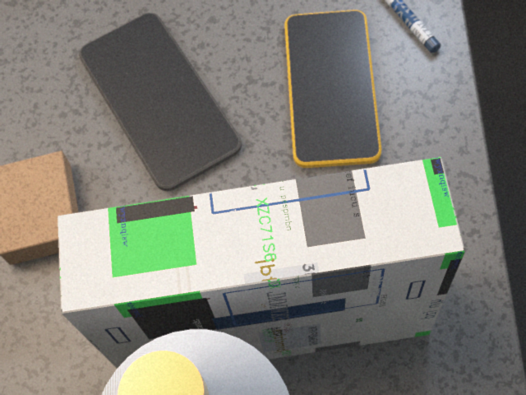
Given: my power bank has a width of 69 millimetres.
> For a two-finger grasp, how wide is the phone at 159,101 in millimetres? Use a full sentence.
The width of the phone at 159,101 is 78 millimetres.
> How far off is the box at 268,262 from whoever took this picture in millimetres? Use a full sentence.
The camera is separated from the box at 268,262 by 455 millimetres.
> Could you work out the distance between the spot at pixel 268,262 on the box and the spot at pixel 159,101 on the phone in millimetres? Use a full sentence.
The Euclidean distance from the spot at pixel 268,262 on the box to the spot at pixel 159,101 on the phone measures 277 millimetres.
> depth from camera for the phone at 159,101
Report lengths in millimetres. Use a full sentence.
Seen from the camera, the phone at 159,101 lies at a depth of 692 millimetres.
